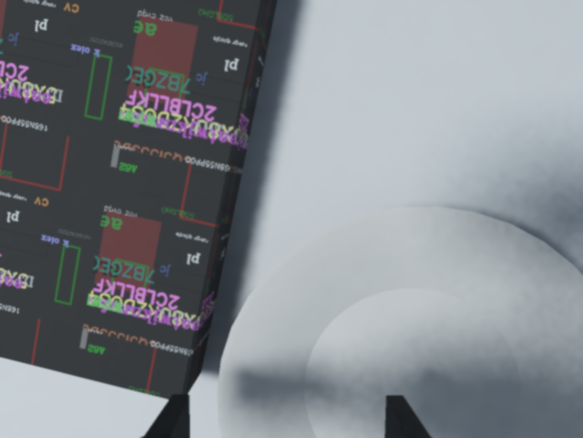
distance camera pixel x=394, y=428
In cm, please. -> ~13.3 centimeters
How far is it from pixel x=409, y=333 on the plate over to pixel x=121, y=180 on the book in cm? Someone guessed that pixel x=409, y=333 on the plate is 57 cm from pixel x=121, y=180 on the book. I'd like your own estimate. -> ~14 centimeters
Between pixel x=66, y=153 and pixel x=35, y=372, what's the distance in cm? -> ~11.5 centimeters
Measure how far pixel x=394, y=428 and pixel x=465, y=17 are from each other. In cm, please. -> ~16.5 centimeters
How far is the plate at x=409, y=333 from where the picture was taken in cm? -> ~18.1 centimeters
